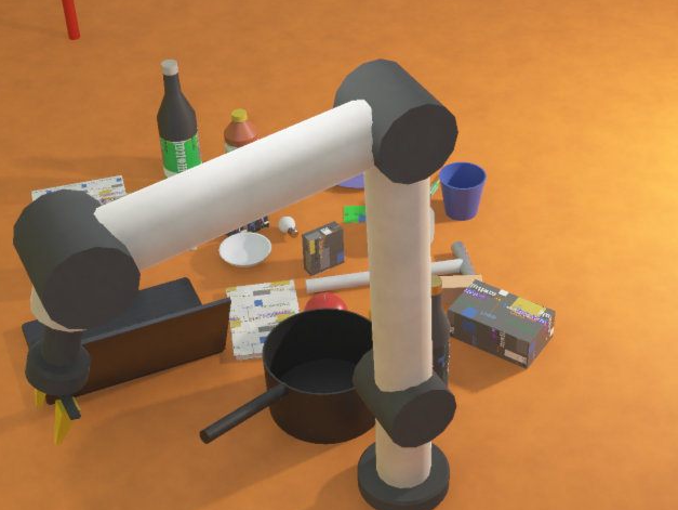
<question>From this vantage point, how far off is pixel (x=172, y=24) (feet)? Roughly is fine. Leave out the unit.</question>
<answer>10</answer>
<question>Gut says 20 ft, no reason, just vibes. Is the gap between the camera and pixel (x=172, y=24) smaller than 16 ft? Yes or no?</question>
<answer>Yes.</answer>
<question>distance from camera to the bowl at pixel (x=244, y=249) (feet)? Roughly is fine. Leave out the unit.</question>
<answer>8</answer>
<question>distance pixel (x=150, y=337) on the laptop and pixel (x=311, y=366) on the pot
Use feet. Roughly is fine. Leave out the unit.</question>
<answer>1</answer>
